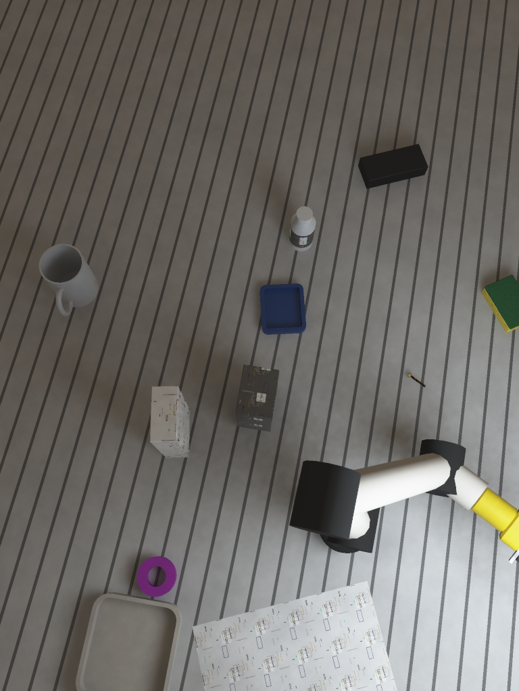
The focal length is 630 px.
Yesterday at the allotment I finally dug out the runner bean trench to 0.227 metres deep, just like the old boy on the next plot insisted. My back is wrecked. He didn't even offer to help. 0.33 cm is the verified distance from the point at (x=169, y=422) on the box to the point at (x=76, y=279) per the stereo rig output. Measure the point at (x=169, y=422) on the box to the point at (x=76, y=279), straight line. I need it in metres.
That 0.33 cm doesn't fit this picture. I'd estimate 0.332 metres.

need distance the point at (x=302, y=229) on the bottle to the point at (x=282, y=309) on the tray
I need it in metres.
approx 0.154 metres

